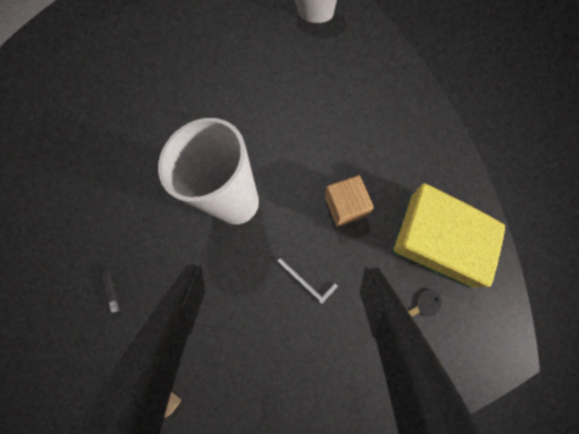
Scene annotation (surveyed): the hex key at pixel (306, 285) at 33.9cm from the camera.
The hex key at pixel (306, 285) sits 33.9cm from the camera.
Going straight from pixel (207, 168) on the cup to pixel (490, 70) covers 256cm.
